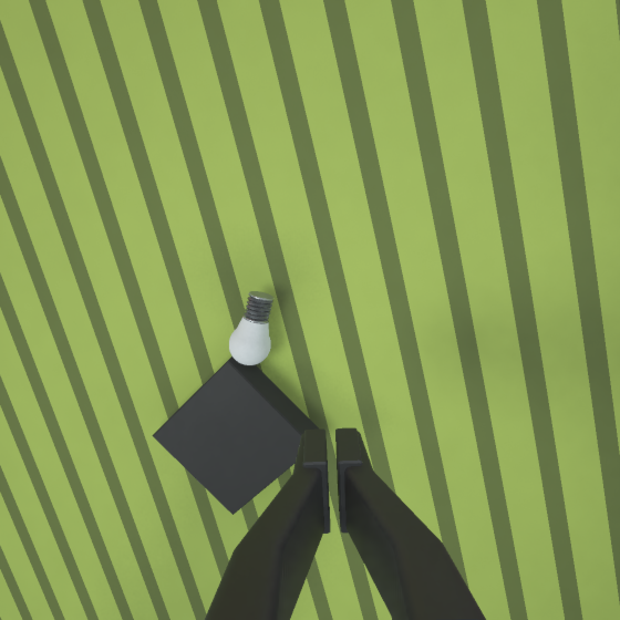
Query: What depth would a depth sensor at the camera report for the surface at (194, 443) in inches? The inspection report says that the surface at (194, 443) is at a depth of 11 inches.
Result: The stated value is 11 inches.
